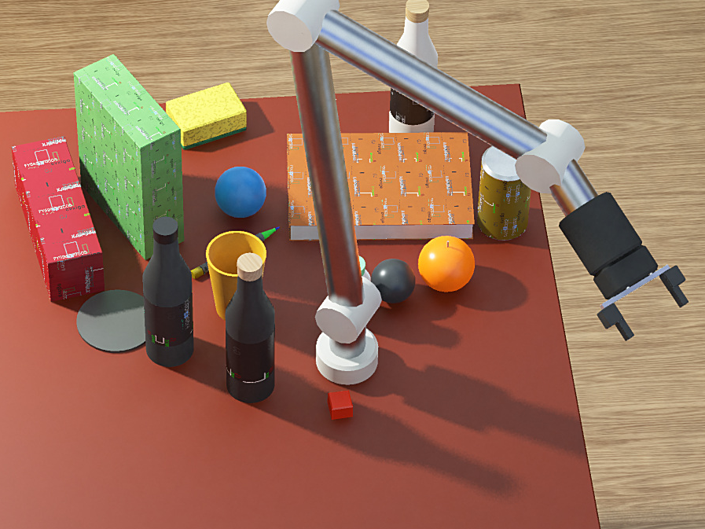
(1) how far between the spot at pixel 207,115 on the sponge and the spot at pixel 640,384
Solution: My estimate is 120 cm.
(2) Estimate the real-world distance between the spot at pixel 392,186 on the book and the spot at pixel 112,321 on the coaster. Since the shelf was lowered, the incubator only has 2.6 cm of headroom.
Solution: They're about 41 cm apart.
